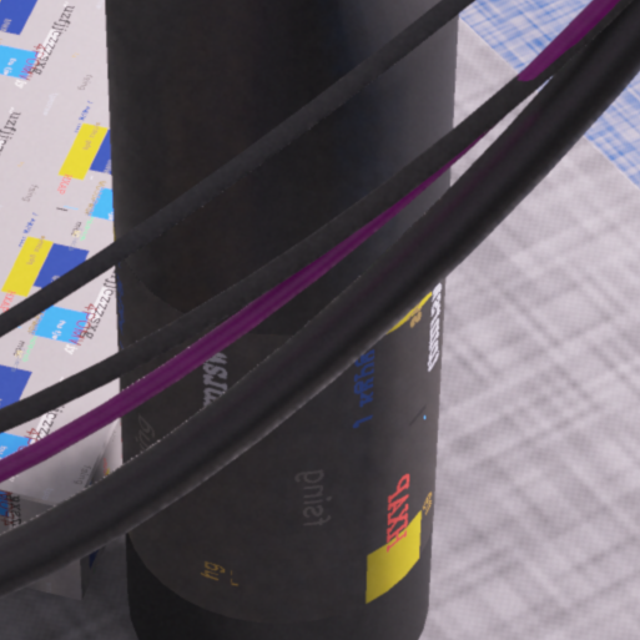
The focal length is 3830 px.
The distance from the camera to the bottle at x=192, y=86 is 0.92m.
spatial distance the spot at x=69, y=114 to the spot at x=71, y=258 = 0.064m
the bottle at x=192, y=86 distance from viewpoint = 0.92m
